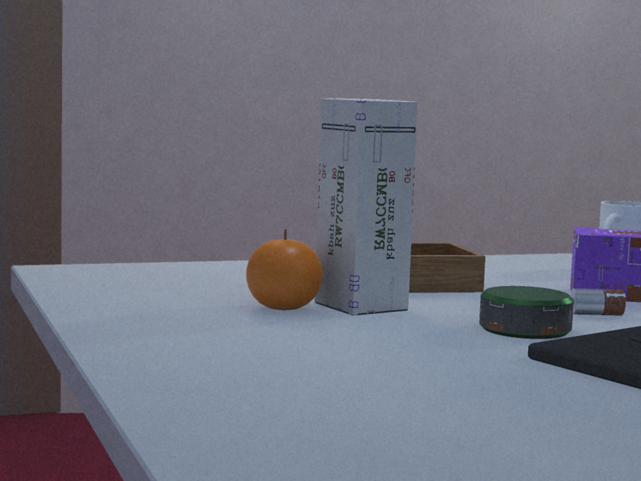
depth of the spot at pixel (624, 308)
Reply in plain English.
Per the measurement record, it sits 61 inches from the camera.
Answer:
The camera depth at the spot at pixel (624, 308) is 61 inches.
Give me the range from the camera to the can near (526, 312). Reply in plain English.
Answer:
The can near (526, 312) has a depth from the camera of 54.6 inches.
